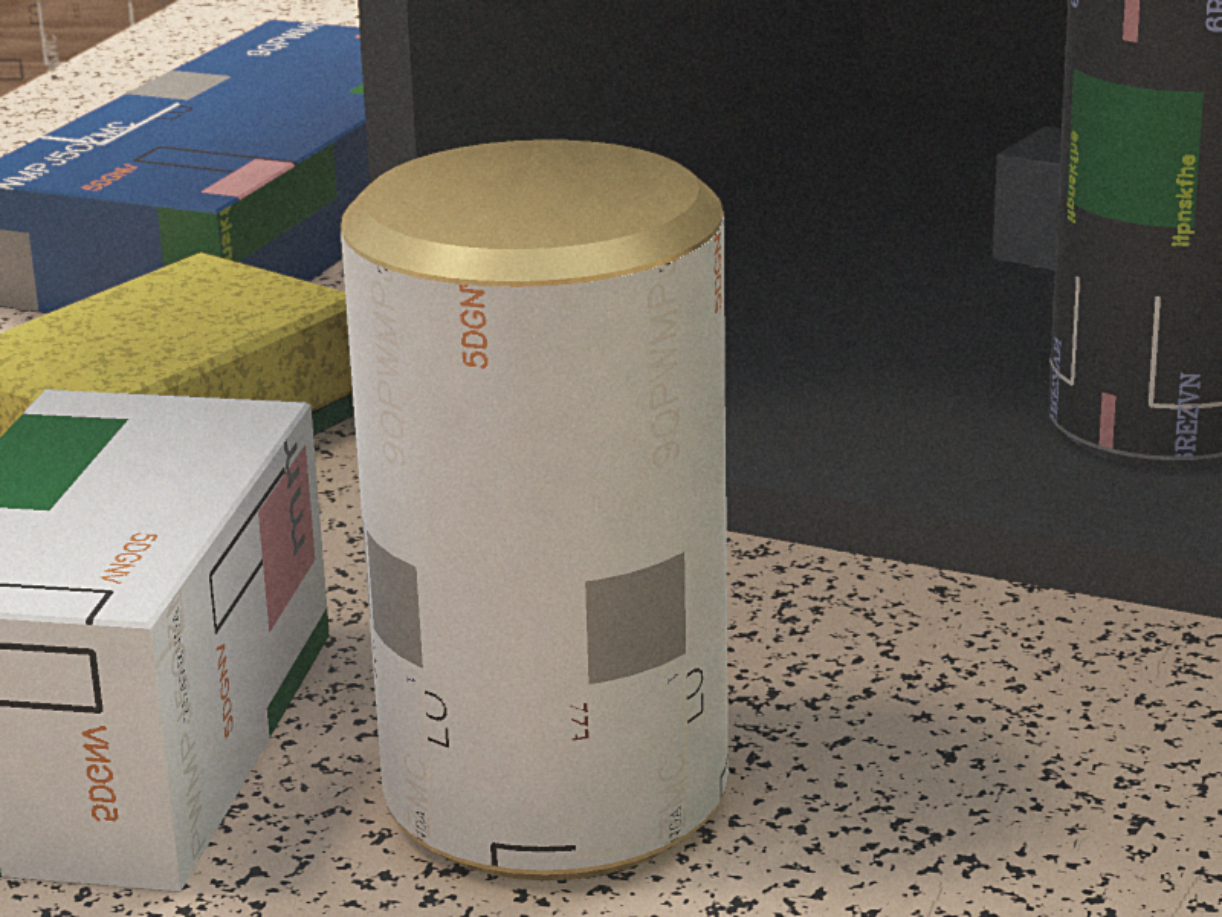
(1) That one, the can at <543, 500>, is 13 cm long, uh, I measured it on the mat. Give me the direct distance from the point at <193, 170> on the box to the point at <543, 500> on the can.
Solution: about 32 cm
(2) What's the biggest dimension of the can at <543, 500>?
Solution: 13 cm
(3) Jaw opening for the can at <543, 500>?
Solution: about 6.3 cm
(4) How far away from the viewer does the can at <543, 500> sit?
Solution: about 42.1 cm
